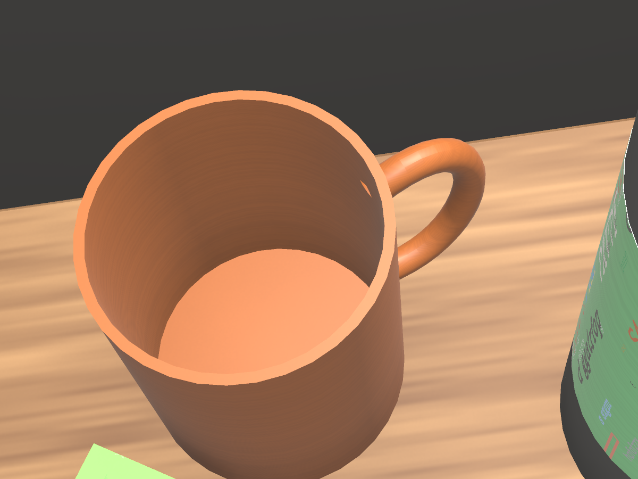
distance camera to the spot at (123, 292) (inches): 15
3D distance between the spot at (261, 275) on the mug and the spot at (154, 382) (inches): 4
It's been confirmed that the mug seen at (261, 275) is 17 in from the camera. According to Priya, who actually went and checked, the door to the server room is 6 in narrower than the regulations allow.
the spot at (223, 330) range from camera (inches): 17
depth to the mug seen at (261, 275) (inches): 17
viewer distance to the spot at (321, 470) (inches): 16
